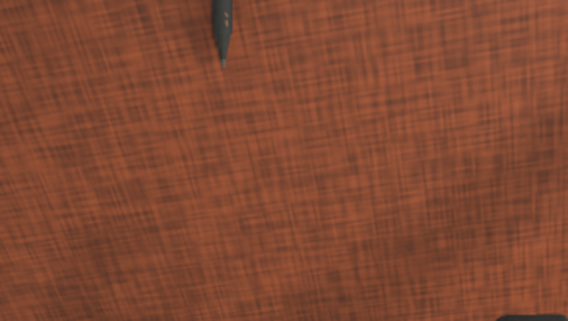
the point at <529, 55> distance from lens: 52.9cm
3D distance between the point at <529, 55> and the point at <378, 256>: 22.4cm
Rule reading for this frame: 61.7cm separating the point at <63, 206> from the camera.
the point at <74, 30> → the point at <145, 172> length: 13.1cm
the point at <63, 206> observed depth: 61.7cm
